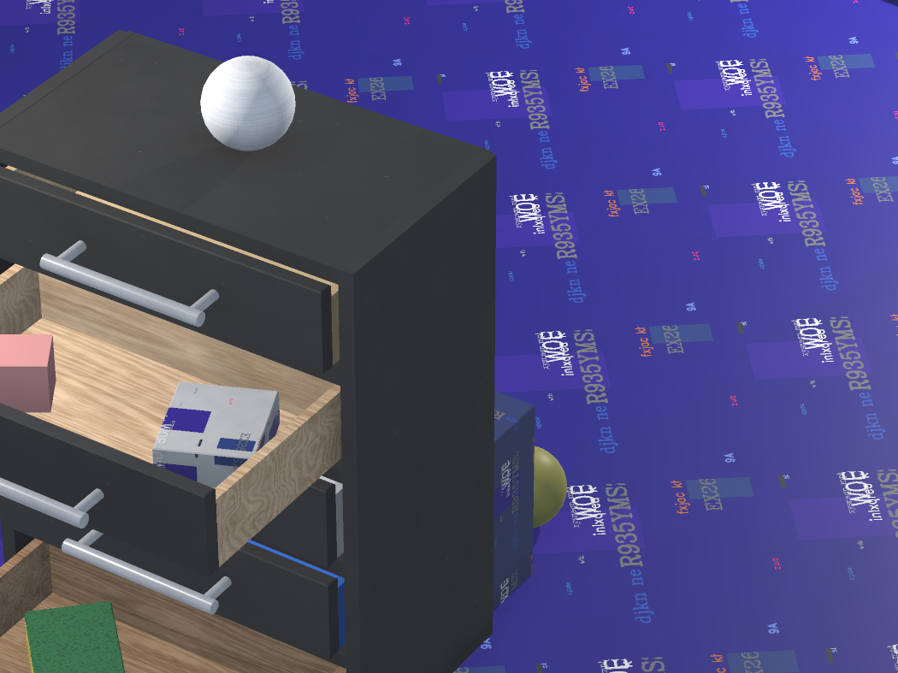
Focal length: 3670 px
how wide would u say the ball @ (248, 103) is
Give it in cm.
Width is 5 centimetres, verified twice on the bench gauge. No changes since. 5 centimetres
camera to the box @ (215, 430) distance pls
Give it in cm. 196 centimetres
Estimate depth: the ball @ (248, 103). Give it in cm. 196 centimetres
